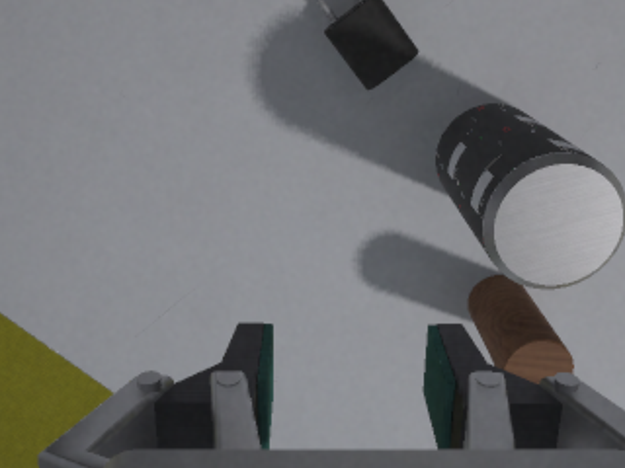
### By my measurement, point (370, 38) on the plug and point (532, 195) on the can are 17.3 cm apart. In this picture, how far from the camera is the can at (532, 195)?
39.7 cm

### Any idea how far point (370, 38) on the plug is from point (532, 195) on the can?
17.3 cm

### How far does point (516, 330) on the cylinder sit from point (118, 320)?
32.3 cm

